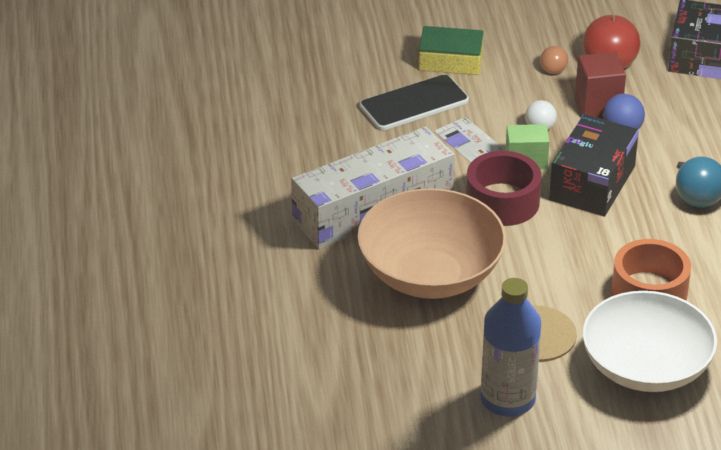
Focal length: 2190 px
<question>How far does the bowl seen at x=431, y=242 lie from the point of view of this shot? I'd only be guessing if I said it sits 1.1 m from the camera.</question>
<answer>2.8 m.</answer>
